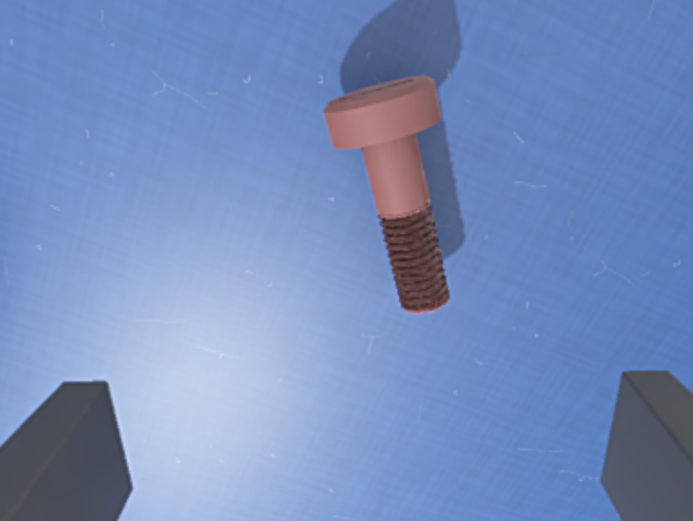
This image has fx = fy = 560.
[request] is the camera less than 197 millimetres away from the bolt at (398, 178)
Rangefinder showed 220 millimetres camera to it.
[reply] no
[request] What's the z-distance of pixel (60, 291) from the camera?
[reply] about 273 millimetres
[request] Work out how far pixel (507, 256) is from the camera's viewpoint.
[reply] about 269 millimetres
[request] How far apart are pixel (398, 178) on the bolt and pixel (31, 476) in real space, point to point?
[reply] about 167 millimetres
